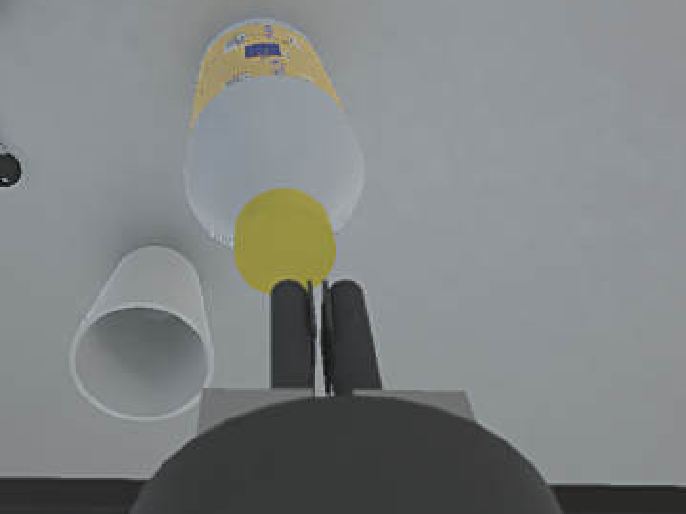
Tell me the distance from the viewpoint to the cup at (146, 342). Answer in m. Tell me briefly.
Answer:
The cup at (146, 342) sits about 0.422 m away.
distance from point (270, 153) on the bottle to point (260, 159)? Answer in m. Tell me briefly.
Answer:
The distance is about 0.004 m.
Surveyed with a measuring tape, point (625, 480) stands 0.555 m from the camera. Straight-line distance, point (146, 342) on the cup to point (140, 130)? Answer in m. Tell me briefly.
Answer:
Straight line: 0.123 m.
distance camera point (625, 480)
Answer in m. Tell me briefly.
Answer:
That's 0.555 m.
